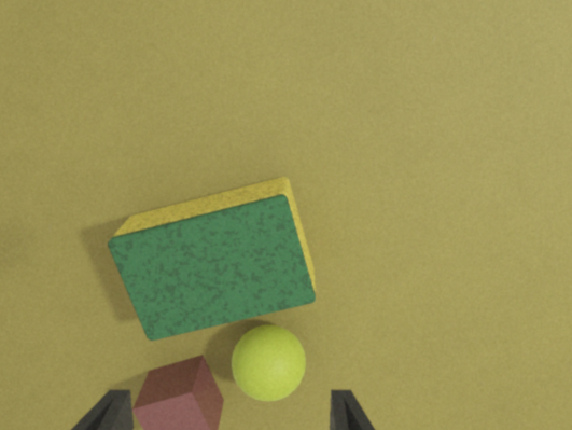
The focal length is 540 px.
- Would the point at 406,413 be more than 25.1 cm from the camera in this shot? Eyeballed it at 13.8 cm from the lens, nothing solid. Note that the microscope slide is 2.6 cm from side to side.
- yes
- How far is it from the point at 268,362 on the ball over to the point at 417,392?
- approximately 10.5 cm
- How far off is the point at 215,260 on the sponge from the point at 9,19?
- approximately 14.6 cm
